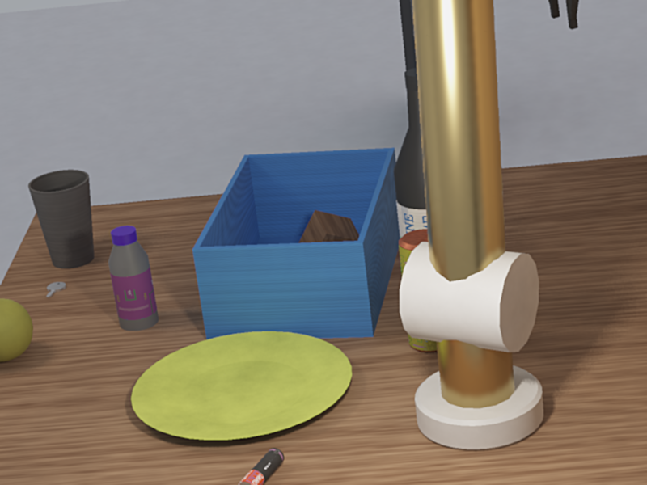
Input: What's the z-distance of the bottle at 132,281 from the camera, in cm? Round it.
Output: 201cm
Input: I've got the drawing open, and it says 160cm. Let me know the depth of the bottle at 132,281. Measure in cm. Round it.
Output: 160cm
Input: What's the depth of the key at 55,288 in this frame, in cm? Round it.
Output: 173cm
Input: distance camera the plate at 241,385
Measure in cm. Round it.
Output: 149cm
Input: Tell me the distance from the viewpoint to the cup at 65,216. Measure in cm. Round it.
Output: 175cm
